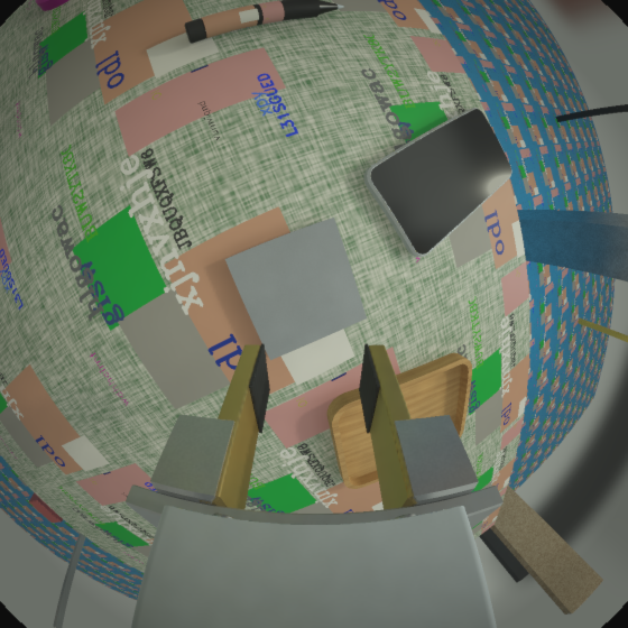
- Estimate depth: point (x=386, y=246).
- approximately 171 mm
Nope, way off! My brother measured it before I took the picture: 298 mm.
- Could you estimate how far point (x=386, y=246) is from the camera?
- 298 mm
